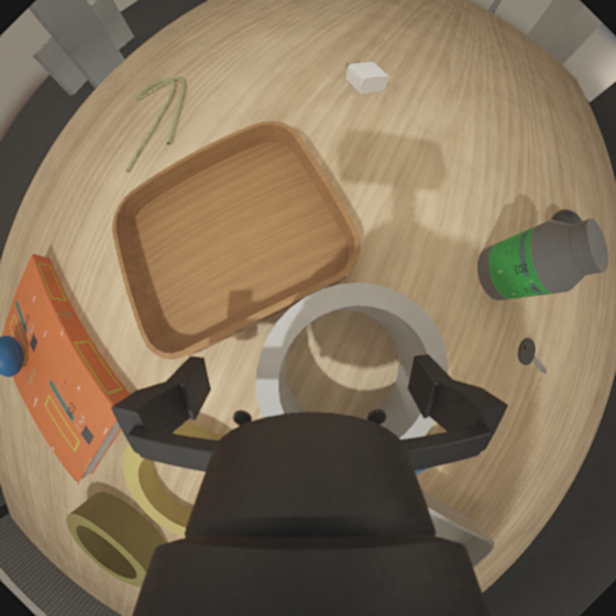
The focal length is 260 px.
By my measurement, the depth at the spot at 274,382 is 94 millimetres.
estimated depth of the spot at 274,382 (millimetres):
94
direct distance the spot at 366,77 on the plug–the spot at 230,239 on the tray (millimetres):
153
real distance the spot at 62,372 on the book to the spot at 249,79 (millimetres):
258
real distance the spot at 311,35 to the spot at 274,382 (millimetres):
304
